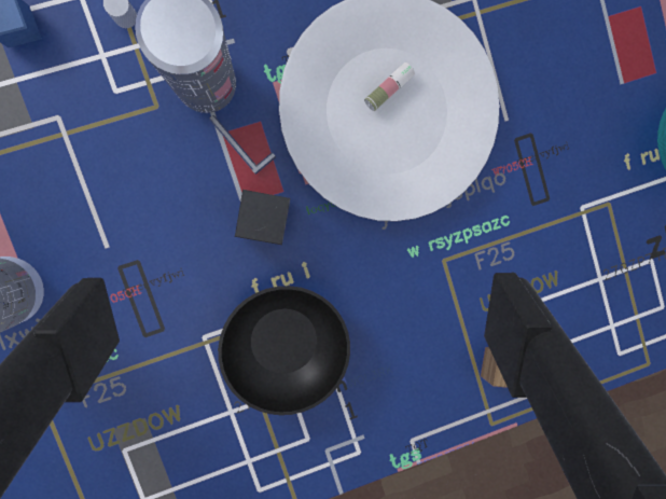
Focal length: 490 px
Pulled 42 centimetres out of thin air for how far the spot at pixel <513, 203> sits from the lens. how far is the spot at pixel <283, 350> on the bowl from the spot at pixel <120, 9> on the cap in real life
32.2 centimetres.
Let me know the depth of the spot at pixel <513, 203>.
47.7 centimetres.
